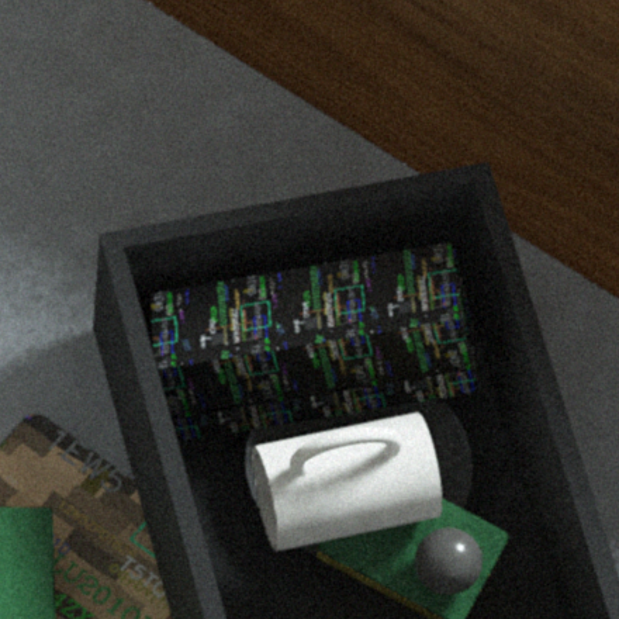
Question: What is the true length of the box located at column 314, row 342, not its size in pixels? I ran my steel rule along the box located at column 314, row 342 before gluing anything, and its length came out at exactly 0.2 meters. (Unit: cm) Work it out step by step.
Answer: Actual size: about 20.0 cm (from the question)
There's nothing to calculate: the length is 20.0 cm.
